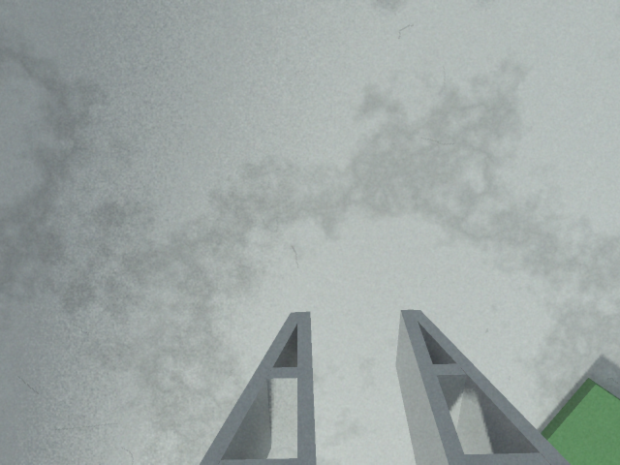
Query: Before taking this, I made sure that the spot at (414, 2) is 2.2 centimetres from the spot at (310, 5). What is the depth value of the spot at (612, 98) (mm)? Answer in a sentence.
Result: The camera is 122 mm from the spot at (612, 98).
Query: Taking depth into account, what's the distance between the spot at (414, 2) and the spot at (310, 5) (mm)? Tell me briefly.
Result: Straight line: 22 mm.
